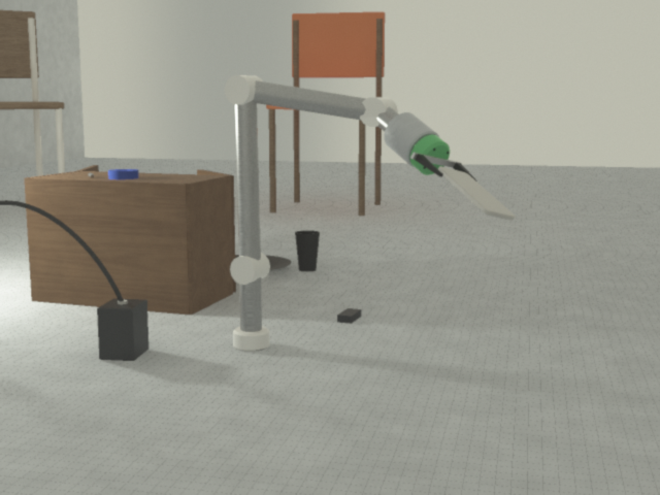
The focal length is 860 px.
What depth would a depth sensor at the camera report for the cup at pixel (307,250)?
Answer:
About 235.2cm
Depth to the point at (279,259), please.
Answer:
About 248.5cm
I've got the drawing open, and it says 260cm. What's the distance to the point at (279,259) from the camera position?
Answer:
260cm
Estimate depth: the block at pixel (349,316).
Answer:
About 190.6cm
